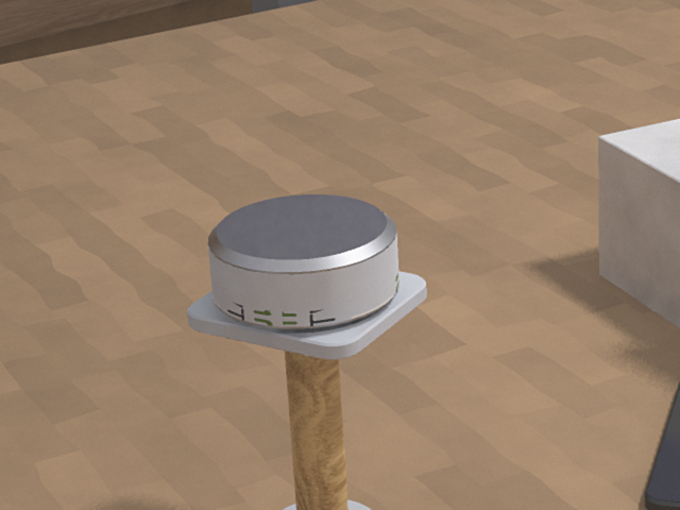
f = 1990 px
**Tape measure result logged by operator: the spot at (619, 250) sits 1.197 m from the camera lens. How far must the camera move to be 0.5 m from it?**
0.697 m.

